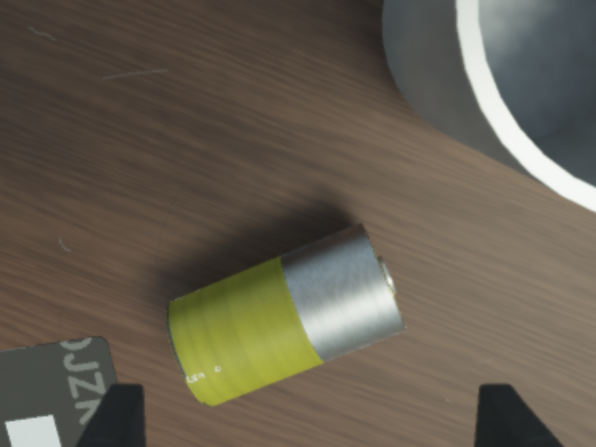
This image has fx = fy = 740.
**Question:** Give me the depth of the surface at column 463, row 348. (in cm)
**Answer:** 23.3 cm

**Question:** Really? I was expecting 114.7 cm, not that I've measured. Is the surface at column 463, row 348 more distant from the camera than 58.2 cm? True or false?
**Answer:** false

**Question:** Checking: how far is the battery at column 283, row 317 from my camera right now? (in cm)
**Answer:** 19.7 cm

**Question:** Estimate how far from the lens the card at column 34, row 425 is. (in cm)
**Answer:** 23.8 cm

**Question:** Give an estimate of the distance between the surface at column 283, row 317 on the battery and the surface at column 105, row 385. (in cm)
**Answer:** 7.5 cm

